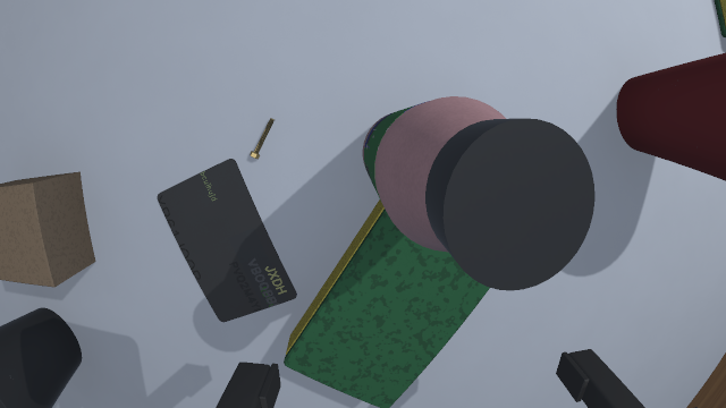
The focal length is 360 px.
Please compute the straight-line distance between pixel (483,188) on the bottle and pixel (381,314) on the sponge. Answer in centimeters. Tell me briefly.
~12.8 centimetres
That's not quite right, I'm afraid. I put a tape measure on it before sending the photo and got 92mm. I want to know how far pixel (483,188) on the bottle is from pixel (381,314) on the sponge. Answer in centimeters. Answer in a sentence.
I get 9.2 centimetres.
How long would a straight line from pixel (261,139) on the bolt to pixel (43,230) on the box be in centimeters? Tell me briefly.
Straight line: 9.7 centimetres.
